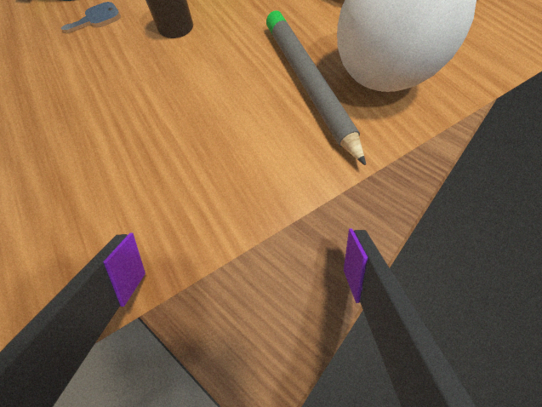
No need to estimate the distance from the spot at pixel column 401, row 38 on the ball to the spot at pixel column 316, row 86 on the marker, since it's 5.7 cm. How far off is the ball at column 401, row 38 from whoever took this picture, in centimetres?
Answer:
13.9 centimetres
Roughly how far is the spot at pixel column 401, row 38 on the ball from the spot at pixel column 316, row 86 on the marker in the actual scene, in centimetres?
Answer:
5.7 centimetres
